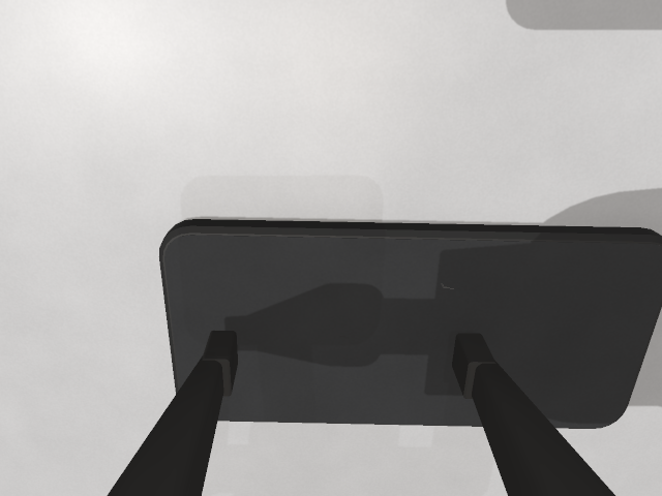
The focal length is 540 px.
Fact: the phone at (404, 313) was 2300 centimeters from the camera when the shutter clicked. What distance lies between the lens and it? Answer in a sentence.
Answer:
2300 centimeters can't be right. It looks like about 15.9 centimeters.
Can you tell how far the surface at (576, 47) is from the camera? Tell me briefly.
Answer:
Looks like 13.6 centimeters.
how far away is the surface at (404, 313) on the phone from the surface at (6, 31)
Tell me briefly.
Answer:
Just about 12.9 centimeters.
